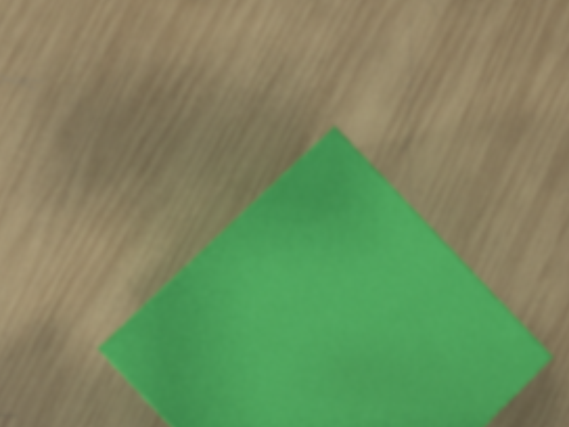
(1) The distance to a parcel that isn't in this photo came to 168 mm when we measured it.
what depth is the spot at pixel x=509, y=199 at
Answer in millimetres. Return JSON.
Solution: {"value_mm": 199}
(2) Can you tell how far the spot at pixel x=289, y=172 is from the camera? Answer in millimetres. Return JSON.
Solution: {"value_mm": 136}
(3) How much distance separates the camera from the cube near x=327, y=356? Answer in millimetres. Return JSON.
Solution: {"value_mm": 136}
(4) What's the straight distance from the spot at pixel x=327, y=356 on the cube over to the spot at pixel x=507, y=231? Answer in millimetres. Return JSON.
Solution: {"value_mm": 86}
